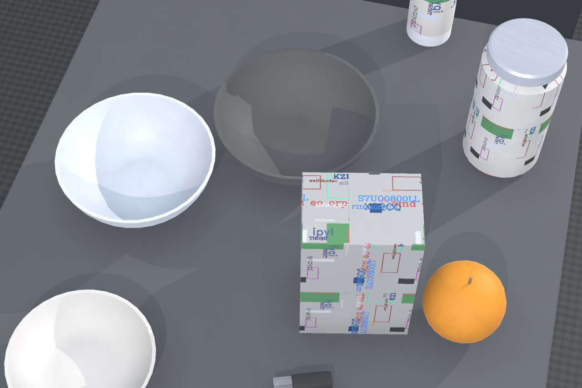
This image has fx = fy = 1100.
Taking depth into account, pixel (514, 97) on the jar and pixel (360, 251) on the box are 209 mm apart.
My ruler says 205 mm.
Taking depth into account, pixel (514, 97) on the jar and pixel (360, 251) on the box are 205 mm apart.
